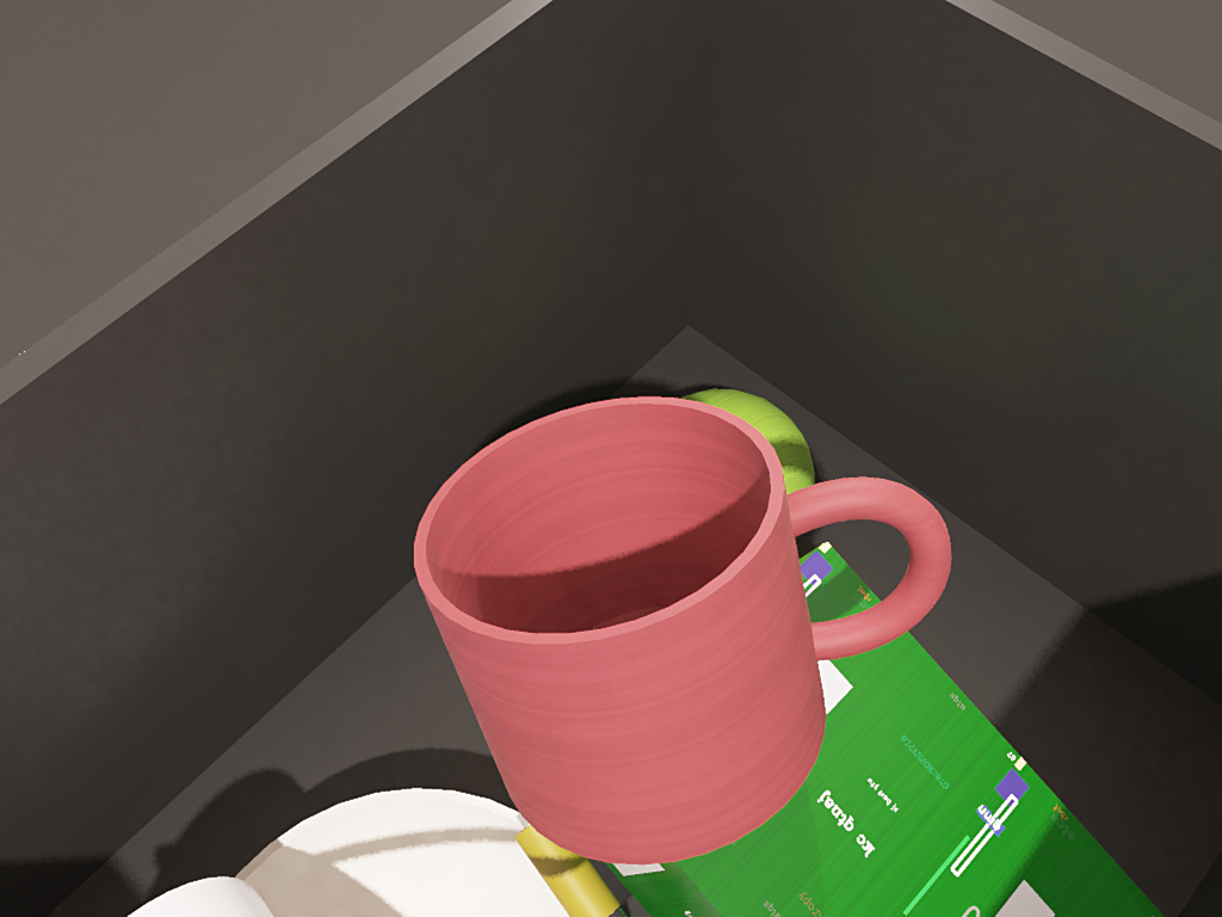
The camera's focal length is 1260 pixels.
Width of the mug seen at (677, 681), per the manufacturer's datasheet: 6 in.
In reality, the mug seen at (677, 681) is 6 in wide.
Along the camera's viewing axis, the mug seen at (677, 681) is 14.3 in out.
